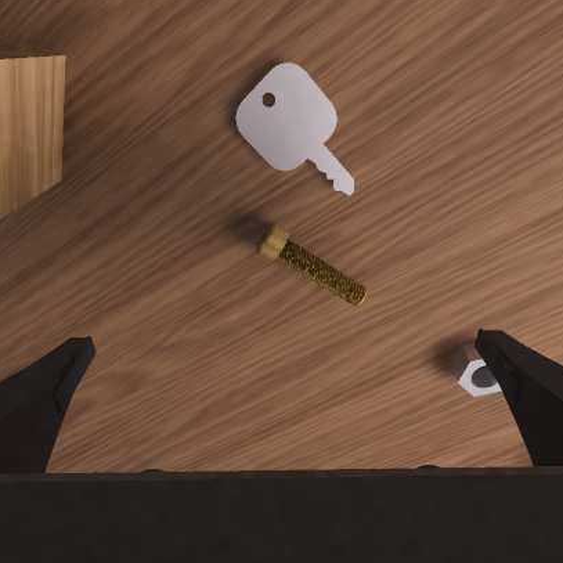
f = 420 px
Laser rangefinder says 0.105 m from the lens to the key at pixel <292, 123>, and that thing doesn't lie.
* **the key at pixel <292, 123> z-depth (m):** 0.105
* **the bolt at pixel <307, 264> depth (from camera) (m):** 0.118
